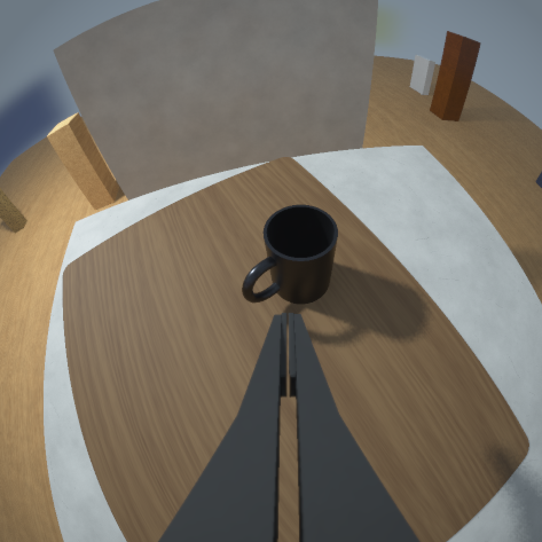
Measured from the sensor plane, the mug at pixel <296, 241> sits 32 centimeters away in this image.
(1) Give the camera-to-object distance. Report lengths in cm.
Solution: It's 32 centimetres away.
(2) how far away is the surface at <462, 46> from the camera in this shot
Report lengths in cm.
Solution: It's 130.5 centimetres away.
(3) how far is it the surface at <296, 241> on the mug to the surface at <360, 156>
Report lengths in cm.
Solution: I get 28.2 centimetres.
